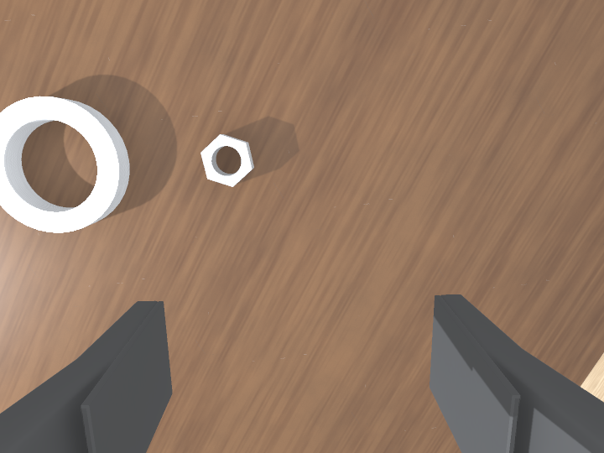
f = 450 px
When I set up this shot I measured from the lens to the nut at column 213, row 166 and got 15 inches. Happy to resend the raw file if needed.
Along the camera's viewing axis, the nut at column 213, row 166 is 15 inches out.
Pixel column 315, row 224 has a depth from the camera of 16.2 inches.
